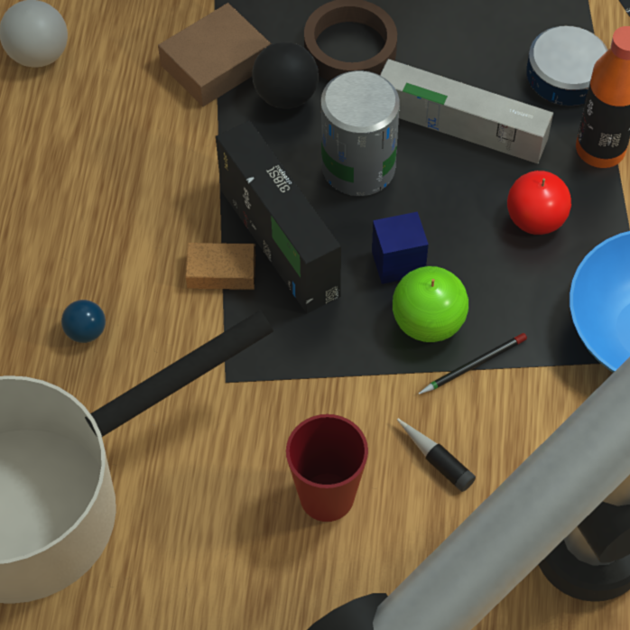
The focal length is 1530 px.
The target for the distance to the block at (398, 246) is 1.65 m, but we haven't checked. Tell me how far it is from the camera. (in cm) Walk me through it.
Actual span ≈ 5.4 cm
Endpoints: (372, 253), (427, 242)
Span in the image = √((427 - 372)² + (253 - 242)²) = 56 px
Depth = focal length × actual span / span in the image = 1530 × 5.4 / 56 = 147.5 cm
